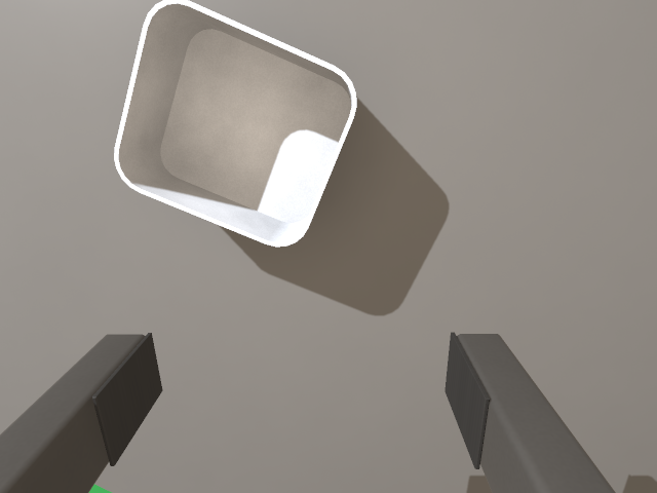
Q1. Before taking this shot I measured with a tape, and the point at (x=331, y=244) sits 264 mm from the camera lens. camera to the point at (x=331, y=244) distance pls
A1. 264 mm.

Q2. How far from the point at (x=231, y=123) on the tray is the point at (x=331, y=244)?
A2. About 102 mm.

